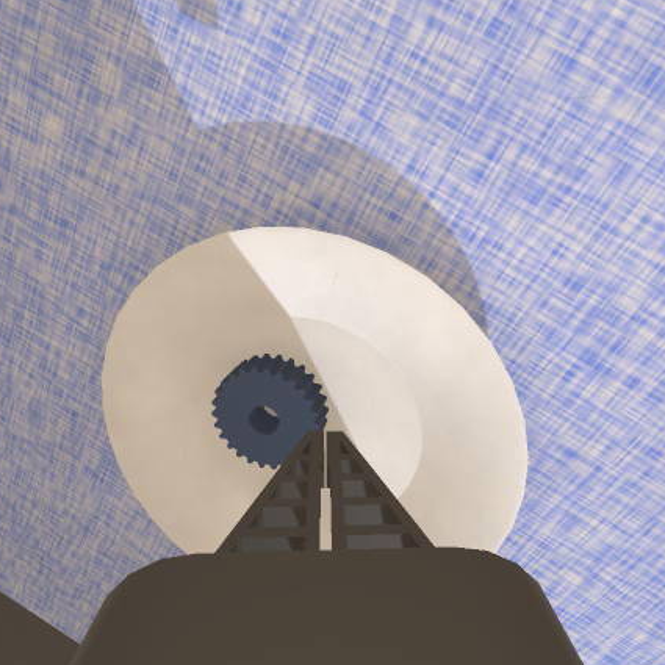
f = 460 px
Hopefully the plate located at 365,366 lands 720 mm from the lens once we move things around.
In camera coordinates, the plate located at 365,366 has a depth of 215 mm.
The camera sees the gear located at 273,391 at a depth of 214 mm.
